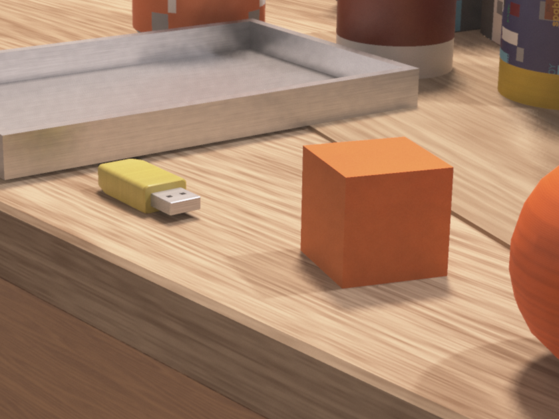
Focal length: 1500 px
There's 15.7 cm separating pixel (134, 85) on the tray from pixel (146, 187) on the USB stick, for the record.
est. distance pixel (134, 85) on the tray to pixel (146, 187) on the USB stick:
15.7 cm
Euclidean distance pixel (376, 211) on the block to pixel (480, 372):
6.8 cm
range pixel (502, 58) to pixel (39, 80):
19.8 cm
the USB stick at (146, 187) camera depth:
49.1 cm
